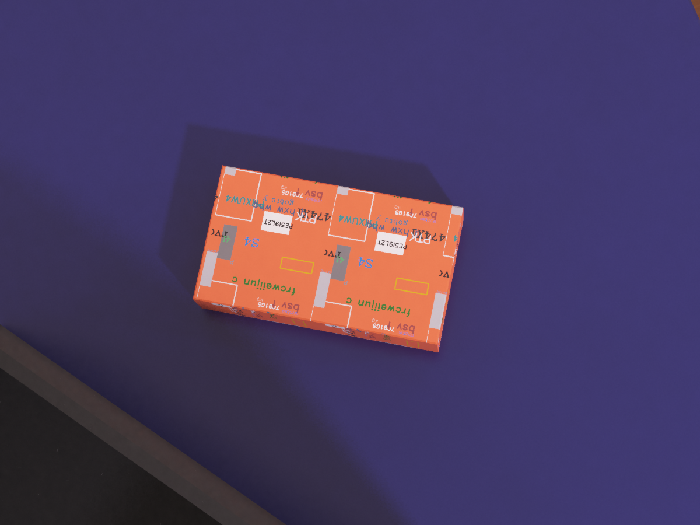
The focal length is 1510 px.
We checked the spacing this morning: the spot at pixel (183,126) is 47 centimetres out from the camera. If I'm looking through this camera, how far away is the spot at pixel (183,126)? 47 centimetres.
